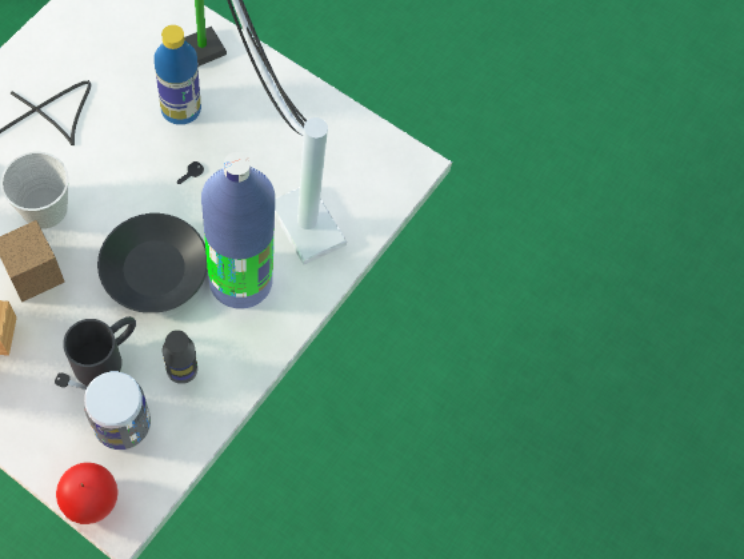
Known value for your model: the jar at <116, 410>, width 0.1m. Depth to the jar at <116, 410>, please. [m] 1.81
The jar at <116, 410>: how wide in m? 0.1
